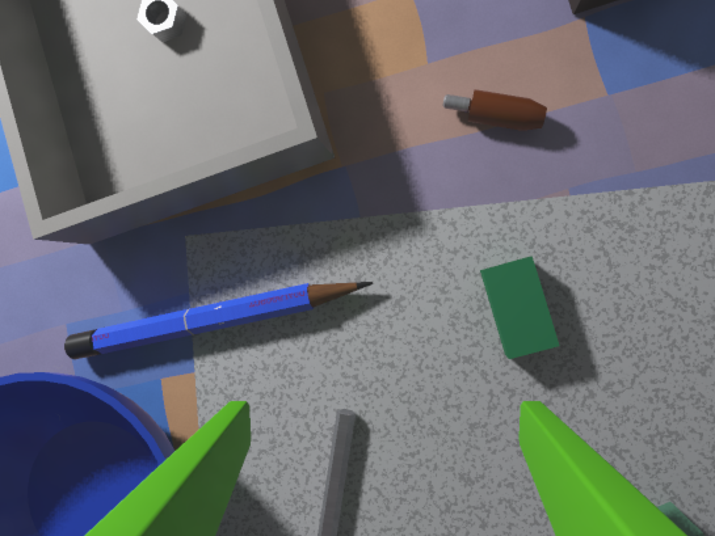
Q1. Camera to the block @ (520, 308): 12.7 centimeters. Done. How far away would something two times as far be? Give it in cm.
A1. 25.4 cm.

